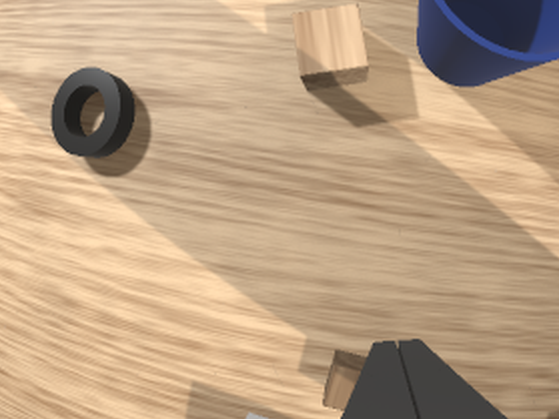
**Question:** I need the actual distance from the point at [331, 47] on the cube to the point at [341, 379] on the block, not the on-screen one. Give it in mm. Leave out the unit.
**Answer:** 172

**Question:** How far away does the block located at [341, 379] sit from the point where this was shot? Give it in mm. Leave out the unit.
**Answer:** 218

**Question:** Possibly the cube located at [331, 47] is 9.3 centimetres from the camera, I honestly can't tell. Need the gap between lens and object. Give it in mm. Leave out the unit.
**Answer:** 203

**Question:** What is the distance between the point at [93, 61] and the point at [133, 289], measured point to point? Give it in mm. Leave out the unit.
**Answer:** 149

